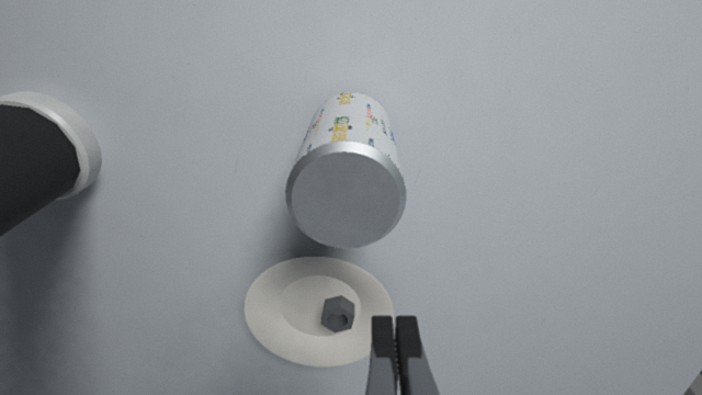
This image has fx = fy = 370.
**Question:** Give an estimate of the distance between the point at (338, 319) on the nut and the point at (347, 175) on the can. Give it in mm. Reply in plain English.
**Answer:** The straight-line distance between the point at (338, 319) on the nut and the point at (347, 175) on the can is 245 mm.

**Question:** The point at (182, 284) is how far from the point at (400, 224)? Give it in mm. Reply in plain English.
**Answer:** The distance from the point at (400, 224) to the point at (182, 284) is 236 mm.

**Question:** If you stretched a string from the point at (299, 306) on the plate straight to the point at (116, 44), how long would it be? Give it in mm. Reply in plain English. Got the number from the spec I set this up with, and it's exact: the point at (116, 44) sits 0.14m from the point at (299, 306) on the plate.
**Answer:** Taking depth into account, the point at (299, 306) on the plate and the point at (116, 44) are 140 mm apart.

